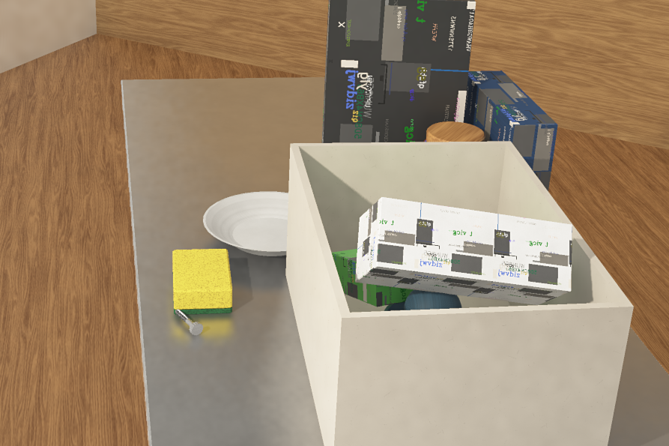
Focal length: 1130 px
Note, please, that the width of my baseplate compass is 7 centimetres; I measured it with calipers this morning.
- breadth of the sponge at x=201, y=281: 6 centimetres
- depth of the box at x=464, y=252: 102 centimetres
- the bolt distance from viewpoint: 122 centimetres
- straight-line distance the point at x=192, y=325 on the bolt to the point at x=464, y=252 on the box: 35 centimetres
